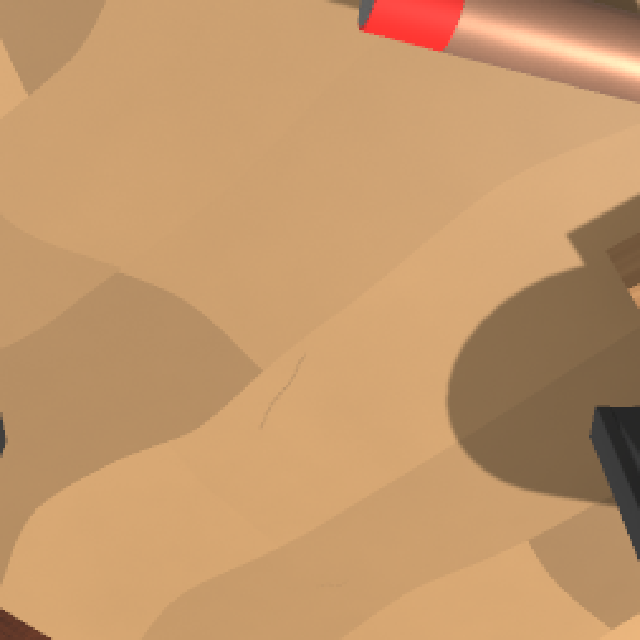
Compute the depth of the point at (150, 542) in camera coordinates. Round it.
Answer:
Close to 30 cm.
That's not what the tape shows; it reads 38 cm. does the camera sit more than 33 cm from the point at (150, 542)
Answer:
Yes.
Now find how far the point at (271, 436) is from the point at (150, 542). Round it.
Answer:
I get 7 cm.
